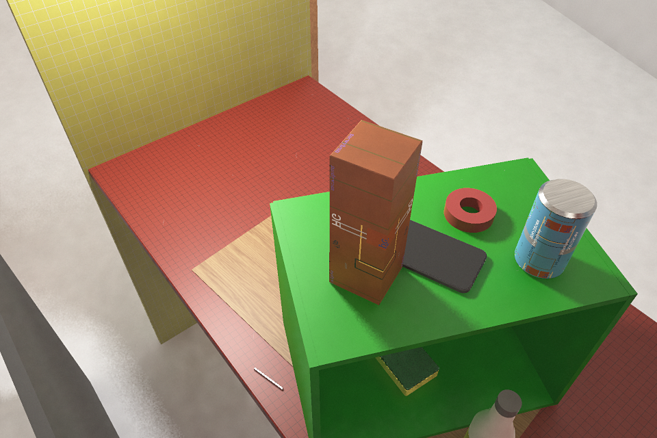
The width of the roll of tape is 3 inches.
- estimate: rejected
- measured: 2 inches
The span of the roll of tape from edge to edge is 2 inches.
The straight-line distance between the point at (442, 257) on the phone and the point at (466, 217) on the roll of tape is 2 inches.
